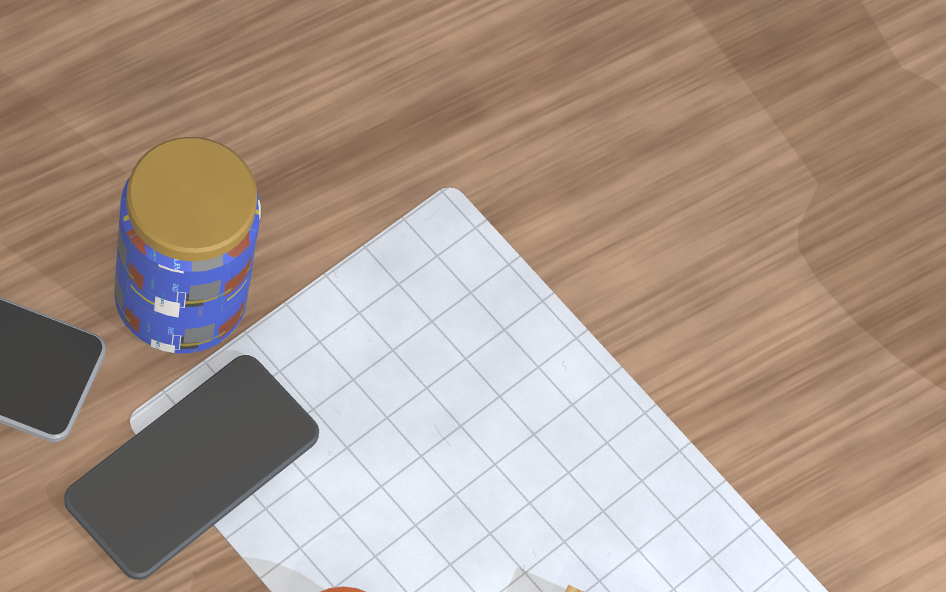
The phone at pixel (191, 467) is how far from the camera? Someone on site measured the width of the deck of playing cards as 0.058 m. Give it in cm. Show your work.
True span ≈ 7.2 cm
Edge pixels: (155, 420), (228, 512)
Span in the image = √((228 - 155)² + (512 - 420)²) = 117 px
Focal length ≈ 3310 px
Depth = focal length × true span / span in the image = 3310 × 7.2 / 117 = 203.7 cm
